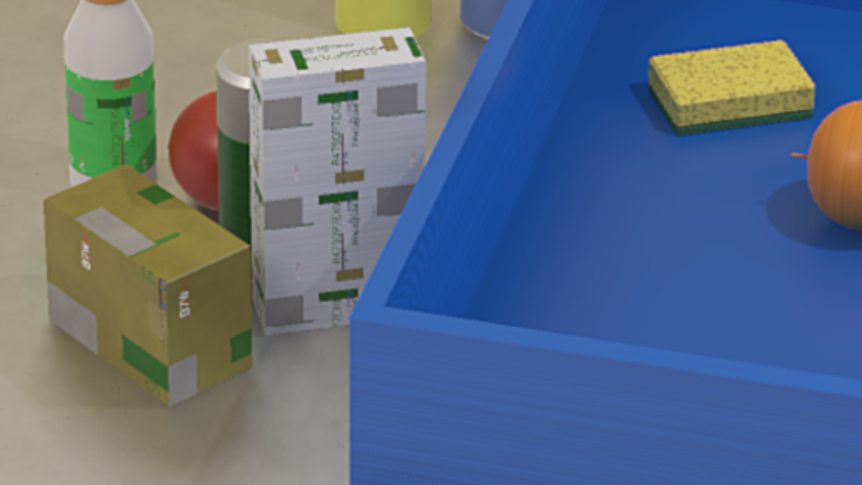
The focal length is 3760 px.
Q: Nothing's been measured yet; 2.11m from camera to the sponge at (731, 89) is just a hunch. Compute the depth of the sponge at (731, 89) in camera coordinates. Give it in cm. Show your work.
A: True size ≈ 9.4 cm
Edges: (653, 98), (808, 78)
Size in pixels = sqrt((808 - 653)^2 + (98 - 78)^2) = 156 px
Distance from the camera = focal length * true size / size in pixels = 3760 * 9.4 / 156 = 226.6 cm
